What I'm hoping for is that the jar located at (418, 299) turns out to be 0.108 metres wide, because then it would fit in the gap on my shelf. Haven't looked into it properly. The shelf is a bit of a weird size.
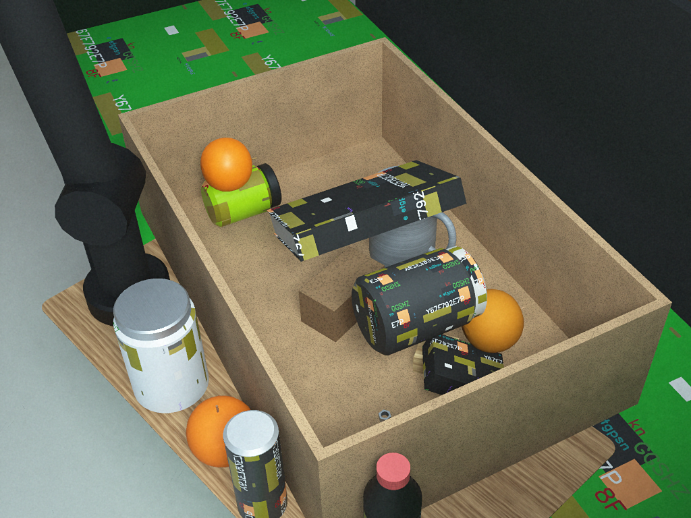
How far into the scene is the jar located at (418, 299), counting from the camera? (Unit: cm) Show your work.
Real size ≈ 8.5 cm
Edges: (405, 260), (434, 336)
Size in pixels = √((434 - 405)² + (336 - 260)²) = 81 px
Focal length ≈ 890 px
Distance from the camera = focal length · real size / size in pixels = 890 · 8.5 / 81 = 93.4 cm
